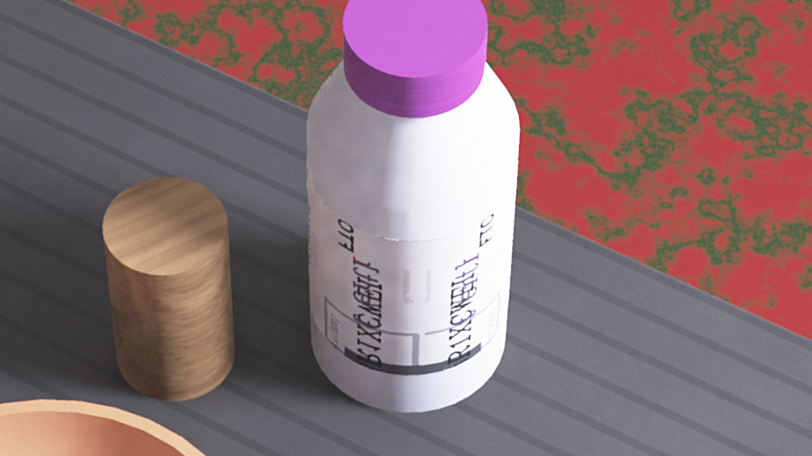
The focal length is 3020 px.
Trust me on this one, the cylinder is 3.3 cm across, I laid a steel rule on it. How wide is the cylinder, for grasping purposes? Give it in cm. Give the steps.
True span = 3.3 cm (as stated)
Answer: 3.3 cm
